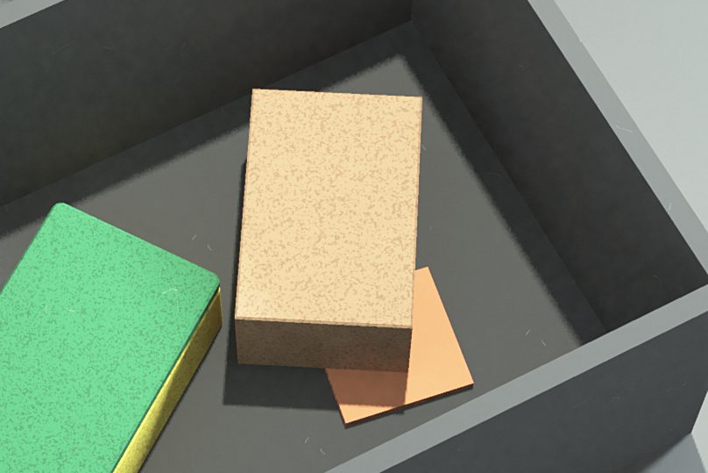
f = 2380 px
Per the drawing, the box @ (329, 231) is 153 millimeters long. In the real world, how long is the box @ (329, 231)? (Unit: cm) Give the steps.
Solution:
Real size ~ 15.3 cm (given)
So the length is 15.3 cm.
